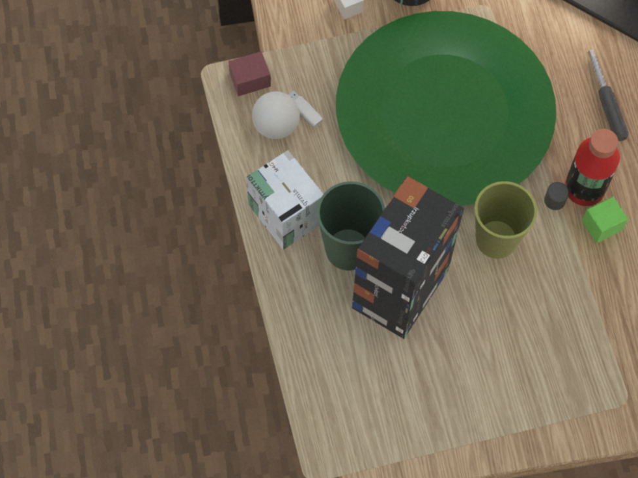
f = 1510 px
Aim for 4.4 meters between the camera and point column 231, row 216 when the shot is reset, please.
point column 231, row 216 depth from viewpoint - 2.7 meters
